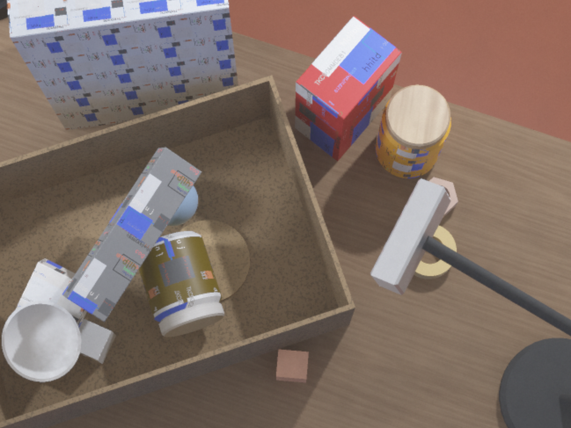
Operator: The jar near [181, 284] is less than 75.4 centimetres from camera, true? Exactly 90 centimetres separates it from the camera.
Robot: Nope
